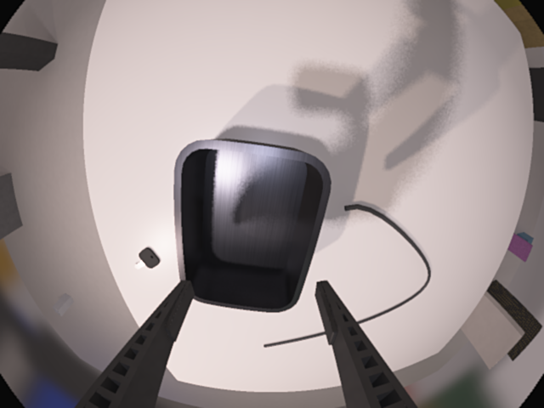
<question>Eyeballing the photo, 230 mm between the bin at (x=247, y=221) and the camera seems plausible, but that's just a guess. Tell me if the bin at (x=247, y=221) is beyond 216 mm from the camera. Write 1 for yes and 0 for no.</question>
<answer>0</answer>
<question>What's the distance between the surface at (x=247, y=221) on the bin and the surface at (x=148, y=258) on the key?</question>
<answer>133 mm</answer>
